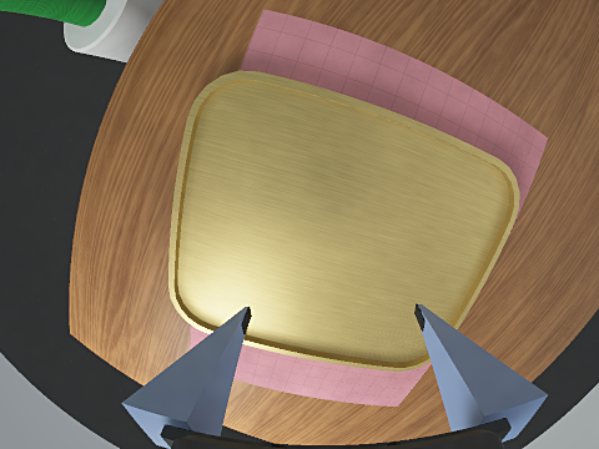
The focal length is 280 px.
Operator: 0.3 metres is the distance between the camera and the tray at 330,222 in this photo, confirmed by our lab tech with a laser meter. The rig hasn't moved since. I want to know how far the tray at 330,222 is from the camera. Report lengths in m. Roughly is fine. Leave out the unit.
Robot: 0.3
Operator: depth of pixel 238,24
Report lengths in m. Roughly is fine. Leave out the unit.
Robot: 0.24
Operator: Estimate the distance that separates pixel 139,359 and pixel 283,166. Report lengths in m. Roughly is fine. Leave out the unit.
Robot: 0.43
